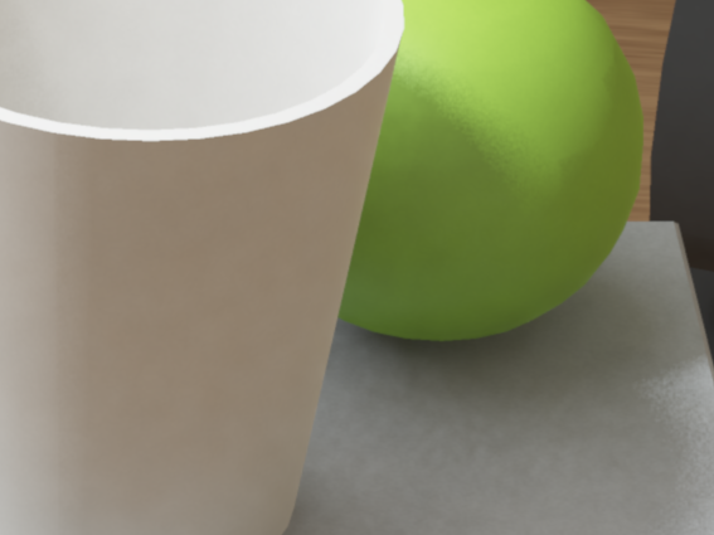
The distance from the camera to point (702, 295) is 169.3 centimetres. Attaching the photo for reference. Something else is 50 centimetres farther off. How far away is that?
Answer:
219.3 centimetres
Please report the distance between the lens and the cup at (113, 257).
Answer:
118.2 centimetres
